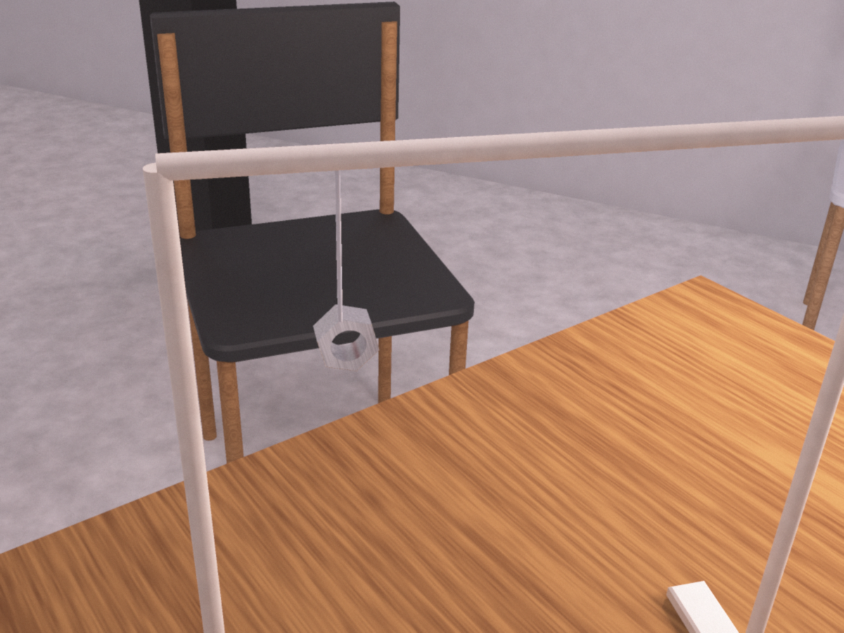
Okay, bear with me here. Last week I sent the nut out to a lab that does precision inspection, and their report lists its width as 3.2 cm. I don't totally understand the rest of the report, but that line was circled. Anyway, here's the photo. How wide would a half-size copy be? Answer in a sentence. Going by the figure you gave, it's 1.6 cm.
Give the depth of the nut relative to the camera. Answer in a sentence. The nut sits 53.1 cm from the camera.
